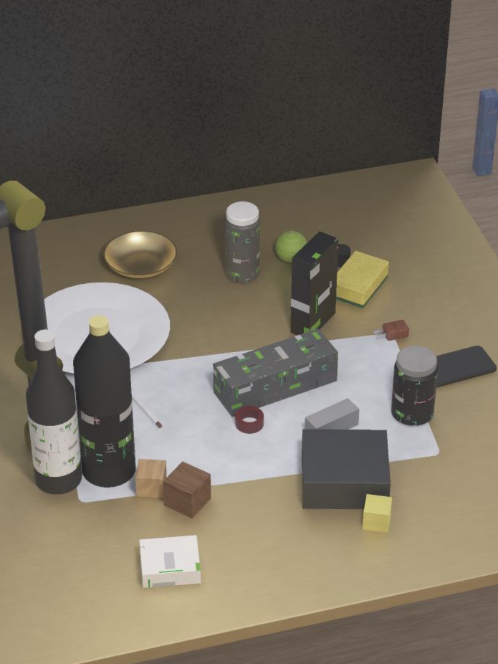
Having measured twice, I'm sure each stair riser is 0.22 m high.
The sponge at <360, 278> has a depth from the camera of 3.18 m.
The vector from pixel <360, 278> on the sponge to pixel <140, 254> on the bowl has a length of 0.43 m.
